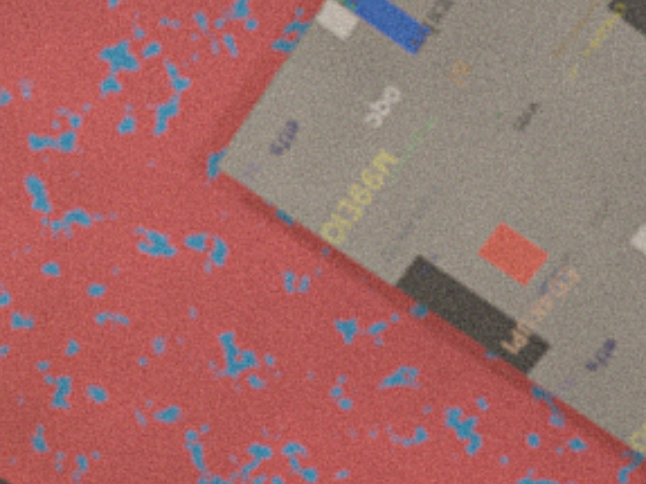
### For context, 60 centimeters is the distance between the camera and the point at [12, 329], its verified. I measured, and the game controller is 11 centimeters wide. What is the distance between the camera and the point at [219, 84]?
56 centimeters

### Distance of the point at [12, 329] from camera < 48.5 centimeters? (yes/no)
no

